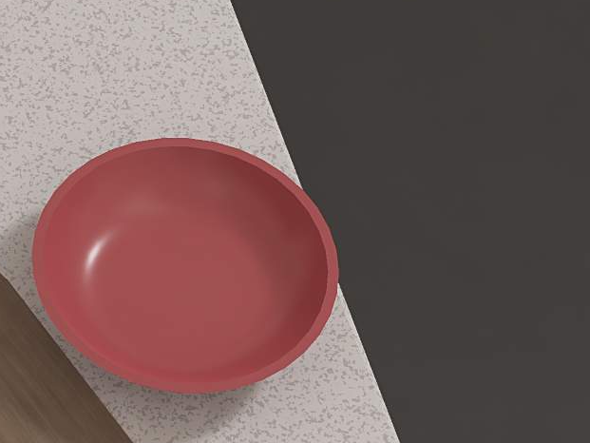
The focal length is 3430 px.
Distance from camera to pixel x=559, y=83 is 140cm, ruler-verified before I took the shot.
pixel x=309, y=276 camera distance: 71.5cm
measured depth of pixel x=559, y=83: 140cm
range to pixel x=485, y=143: 137.8cm
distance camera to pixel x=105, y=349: 70.2cm
